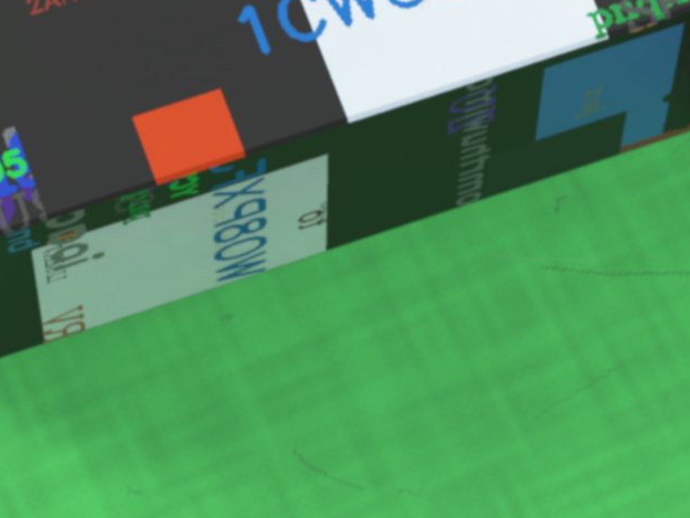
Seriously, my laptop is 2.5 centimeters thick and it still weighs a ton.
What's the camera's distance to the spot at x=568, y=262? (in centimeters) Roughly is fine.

about 80 centimeters

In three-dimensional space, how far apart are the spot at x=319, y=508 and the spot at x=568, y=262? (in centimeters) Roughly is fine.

about 7 centimeters

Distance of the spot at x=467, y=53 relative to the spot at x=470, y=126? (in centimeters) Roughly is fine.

about 2 centimeters

